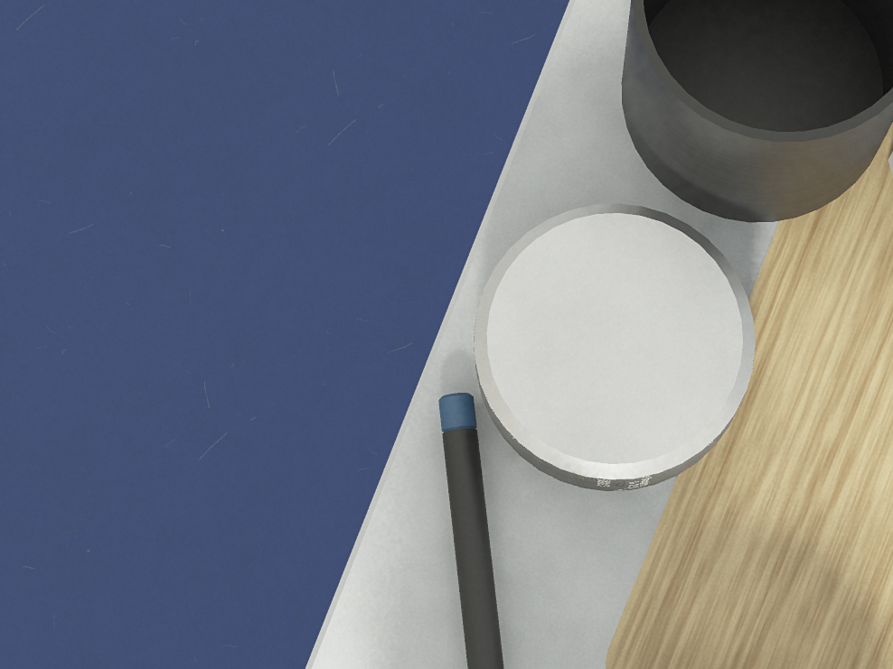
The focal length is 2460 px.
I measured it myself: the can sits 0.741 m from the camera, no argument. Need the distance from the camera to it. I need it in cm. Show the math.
Distance from the camera ≈ 74.1 cm (given)
So the depth is 74.1 cm.
